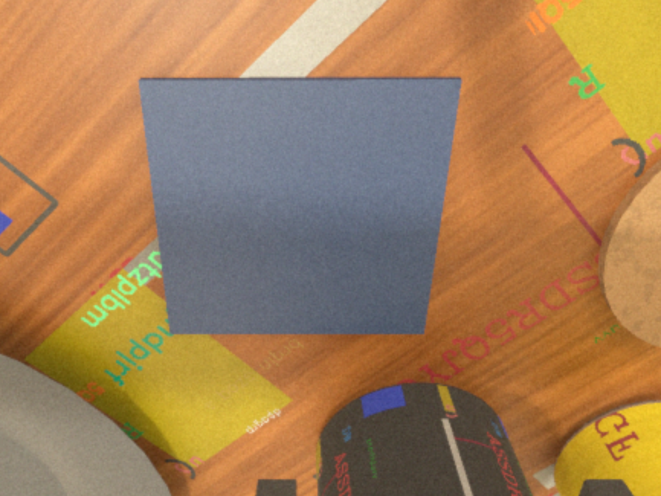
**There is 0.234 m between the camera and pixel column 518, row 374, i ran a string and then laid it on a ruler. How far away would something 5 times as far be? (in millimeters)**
1170 mm

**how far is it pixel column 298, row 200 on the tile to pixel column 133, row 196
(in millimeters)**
53 mm

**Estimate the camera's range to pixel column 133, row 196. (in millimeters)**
183 mm

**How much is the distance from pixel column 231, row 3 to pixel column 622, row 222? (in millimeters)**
140 mm

